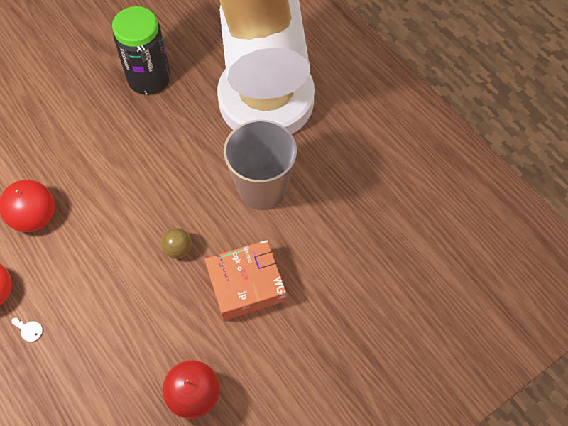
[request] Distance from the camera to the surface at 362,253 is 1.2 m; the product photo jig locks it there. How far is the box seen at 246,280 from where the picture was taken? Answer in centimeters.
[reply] 114 centimetres
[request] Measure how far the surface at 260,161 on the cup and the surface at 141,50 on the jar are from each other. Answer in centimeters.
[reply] 26.4 centimetres
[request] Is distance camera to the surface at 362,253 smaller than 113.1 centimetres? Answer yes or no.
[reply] no
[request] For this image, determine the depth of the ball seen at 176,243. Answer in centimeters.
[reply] 115.8 centimetres
